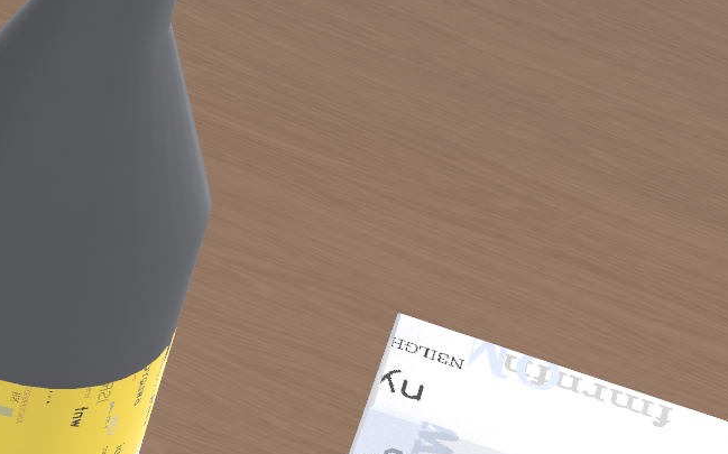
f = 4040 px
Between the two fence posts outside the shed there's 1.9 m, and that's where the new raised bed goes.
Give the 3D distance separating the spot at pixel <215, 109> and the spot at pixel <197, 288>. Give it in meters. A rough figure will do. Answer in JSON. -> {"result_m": 0.19}
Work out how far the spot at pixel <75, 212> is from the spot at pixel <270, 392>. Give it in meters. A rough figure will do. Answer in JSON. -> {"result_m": 1.57}
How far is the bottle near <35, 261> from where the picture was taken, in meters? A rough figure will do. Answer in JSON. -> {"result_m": 0.95}
